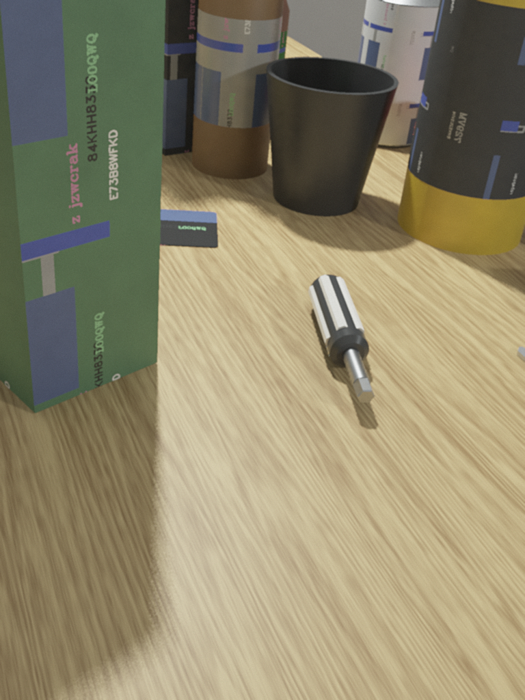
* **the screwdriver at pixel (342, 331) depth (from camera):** 406 millimetres
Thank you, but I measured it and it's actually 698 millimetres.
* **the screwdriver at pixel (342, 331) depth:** 698 millimetres
